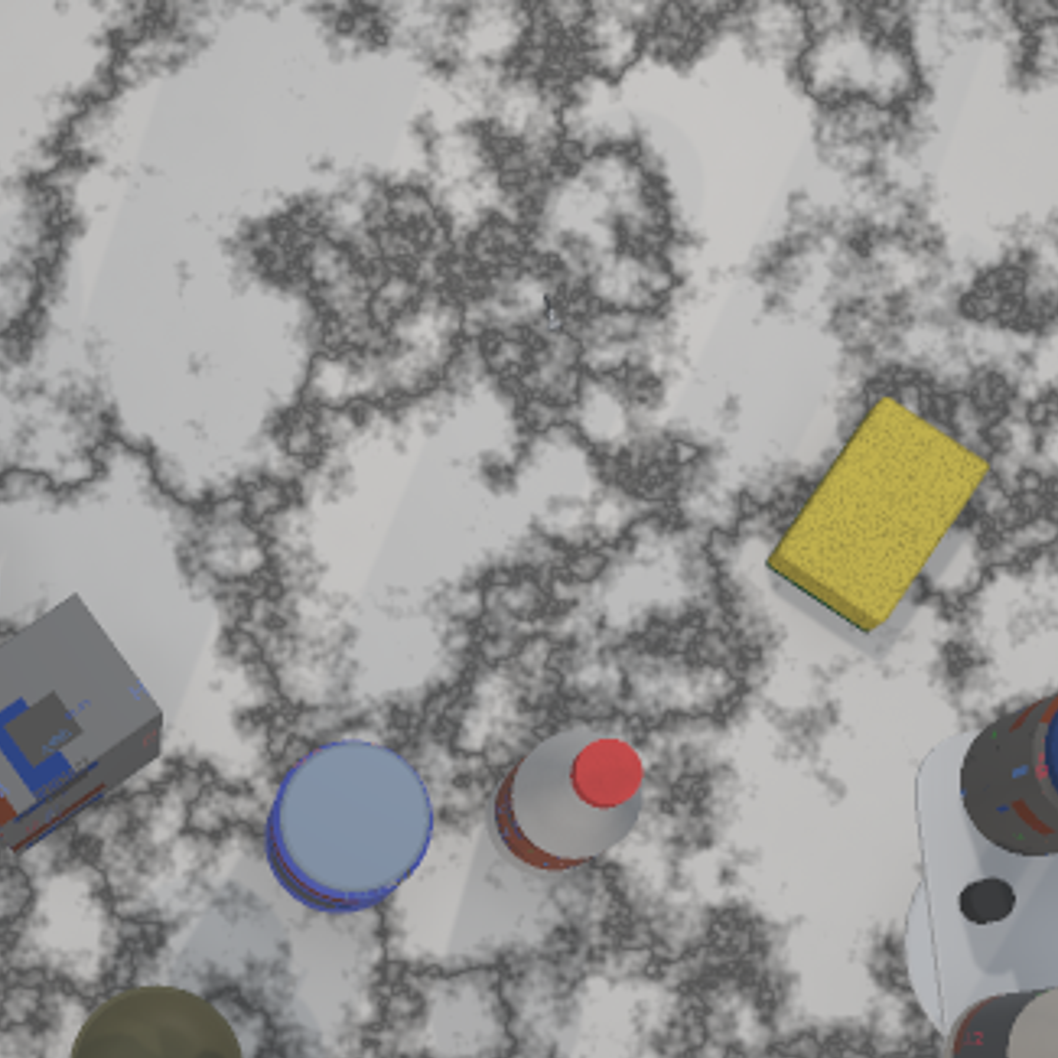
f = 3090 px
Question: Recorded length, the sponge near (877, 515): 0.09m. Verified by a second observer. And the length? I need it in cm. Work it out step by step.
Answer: Physical span ≈ 9.0 cm (your figure)
No estimate is needed, so the answer is 9.0 cm.
